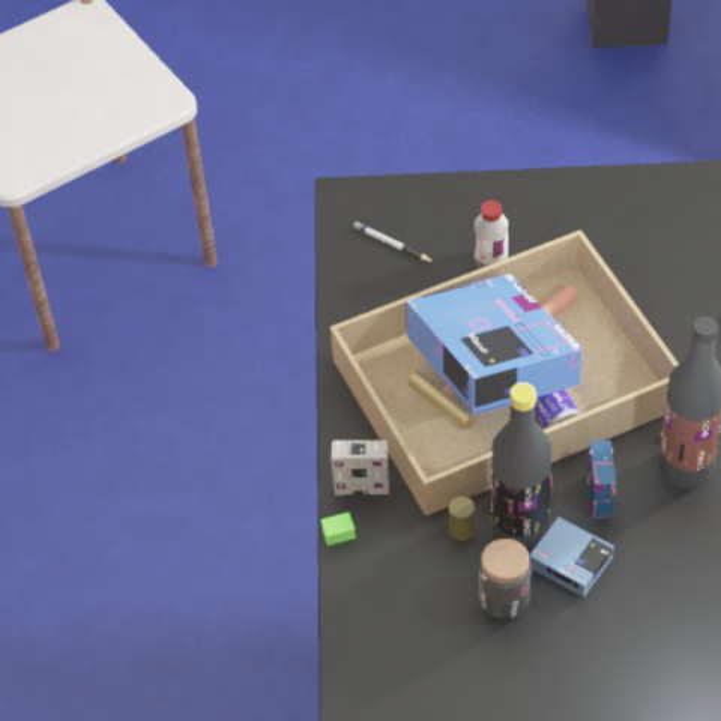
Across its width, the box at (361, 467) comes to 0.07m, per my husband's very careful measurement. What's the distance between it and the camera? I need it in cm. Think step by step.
Real span ≈ 7.0 cm (as stated)
Opposite edges: (332, 467), (388, 467)
Span in the image = 388 − 332 = 56 px
Focal length ≈ 1960 px
Depth = focal length × real span ÷ span in the image = 1960 × 7.0 ÷ 56 = 245.0 cm
